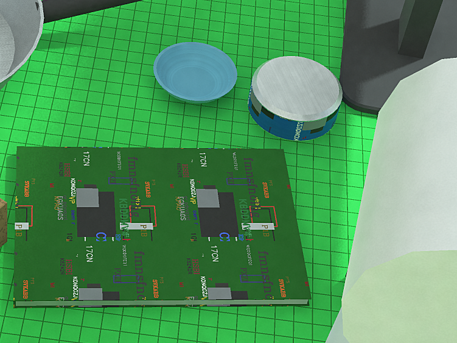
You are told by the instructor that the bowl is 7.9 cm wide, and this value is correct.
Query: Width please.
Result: 7.9 cm
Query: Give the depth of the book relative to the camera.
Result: 98.7 cm
